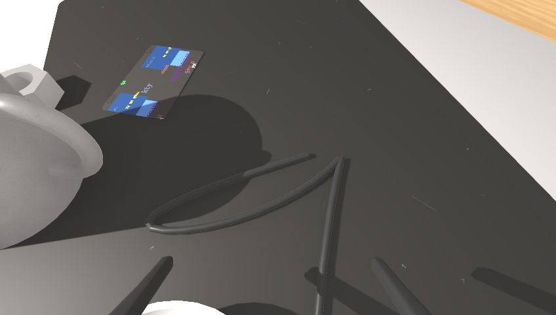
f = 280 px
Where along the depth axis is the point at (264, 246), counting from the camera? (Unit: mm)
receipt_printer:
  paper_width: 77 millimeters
155
